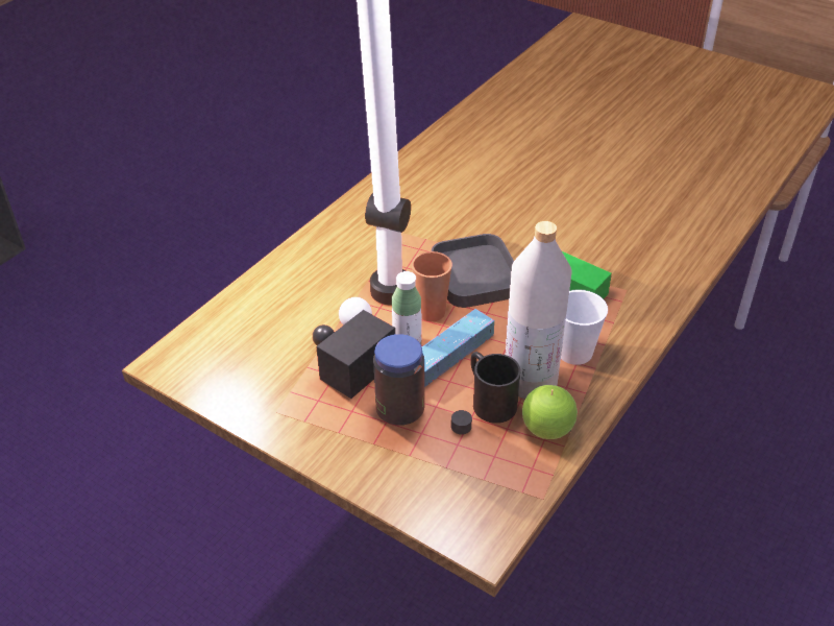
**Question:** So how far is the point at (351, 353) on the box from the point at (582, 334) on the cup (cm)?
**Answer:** 37 centimetres

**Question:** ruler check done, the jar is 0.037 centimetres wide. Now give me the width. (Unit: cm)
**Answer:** I think there's been a mix-up: it looks like 7 centimetres, not 0.037 centimetres.

